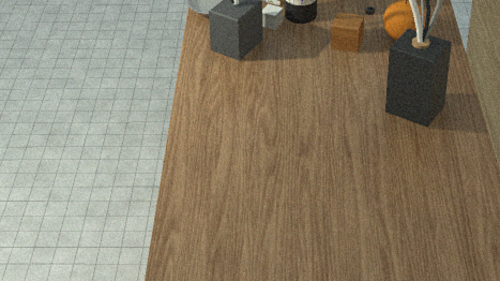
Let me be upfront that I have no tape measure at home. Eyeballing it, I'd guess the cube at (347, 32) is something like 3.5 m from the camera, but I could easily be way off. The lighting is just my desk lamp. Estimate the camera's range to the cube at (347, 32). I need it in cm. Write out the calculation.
Real size ≈ 5.6 cm
Edge pixels: (330, 29), (362, 34)
Size in pixels = √((362 - 330)² + (34 - 29)²) = 32 px
Focal length ≈ 930 px
Depth = focal length · real size / size in pixels = 930 · 5.6 / 32 = 162.8 cm
